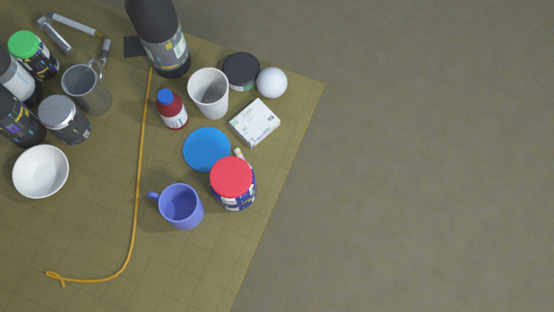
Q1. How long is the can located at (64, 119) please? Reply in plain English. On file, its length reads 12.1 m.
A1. That 12.1 m doesn't fit this picture. I'd estimate 12.1 cm.

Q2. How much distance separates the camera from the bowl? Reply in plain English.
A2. That's 114.2 cm.

